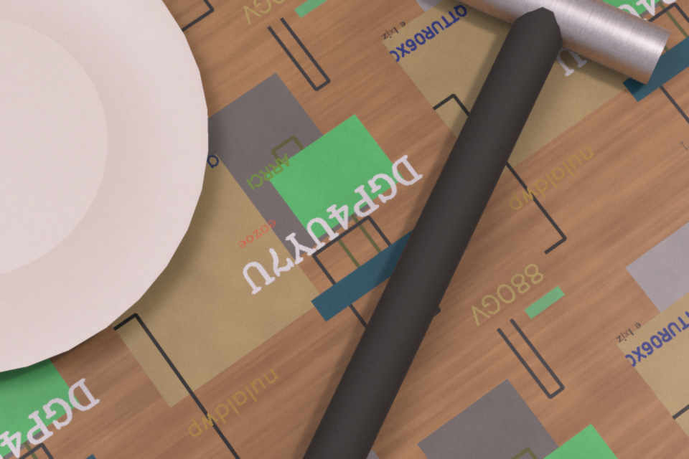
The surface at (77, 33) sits 88 centimetres from the camera.
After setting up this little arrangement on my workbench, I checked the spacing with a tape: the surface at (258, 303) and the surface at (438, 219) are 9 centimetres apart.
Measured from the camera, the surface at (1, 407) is 84 centimetres away.
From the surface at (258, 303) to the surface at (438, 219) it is 9 centimetres.
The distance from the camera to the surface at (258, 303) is 85 centimetres.
